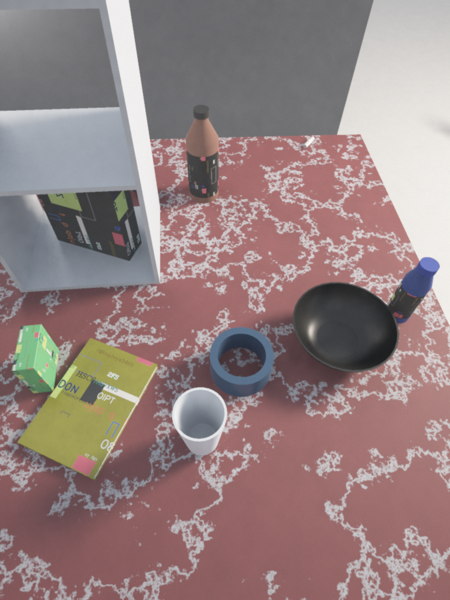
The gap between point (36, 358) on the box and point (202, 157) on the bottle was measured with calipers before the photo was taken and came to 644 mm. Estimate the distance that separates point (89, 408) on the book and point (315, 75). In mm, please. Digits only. 1383
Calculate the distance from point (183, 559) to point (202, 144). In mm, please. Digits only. 909
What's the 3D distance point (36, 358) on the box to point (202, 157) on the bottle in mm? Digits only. 644
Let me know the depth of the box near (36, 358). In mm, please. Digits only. 753
